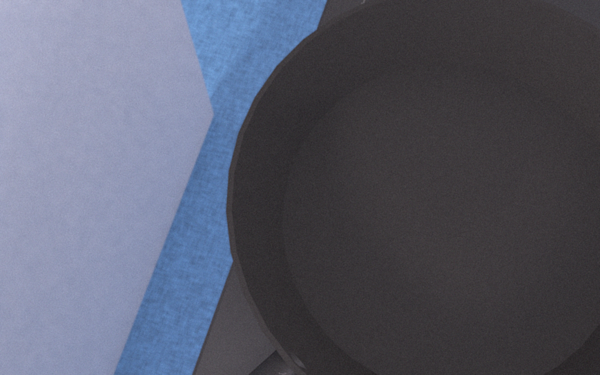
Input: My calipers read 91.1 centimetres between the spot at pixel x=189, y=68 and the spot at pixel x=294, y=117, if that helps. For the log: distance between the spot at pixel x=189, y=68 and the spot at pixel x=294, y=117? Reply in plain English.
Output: The 3D distance between the spot at pixel x=189, y=68 and the spot at pixel x=294, y=117 comes to 91.1 centimetres.
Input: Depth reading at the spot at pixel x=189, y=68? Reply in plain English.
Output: Along the camera's viewing axis, the spot at pixel x=189, y=68 is 150.5 centimetres out.
